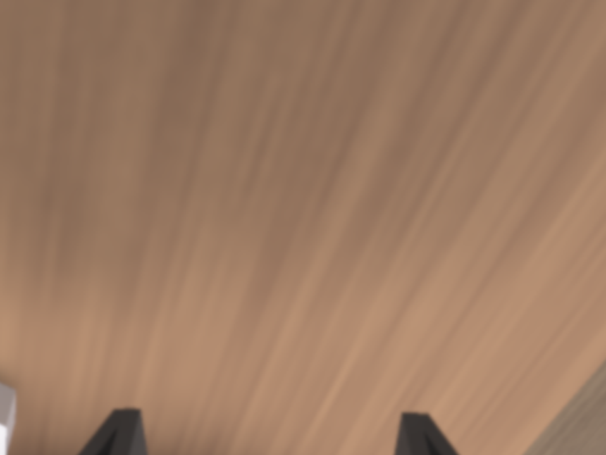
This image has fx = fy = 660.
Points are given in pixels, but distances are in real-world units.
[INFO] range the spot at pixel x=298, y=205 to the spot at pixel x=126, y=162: 32 millimetres
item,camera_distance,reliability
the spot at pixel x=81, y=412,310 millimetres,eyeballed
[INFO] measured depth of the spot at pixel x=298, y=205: 122 millimetres
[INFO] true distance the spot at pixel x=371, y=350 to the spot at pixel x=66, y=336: 67 millimetres
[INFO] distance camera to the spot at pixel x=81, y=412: 149 millimetres
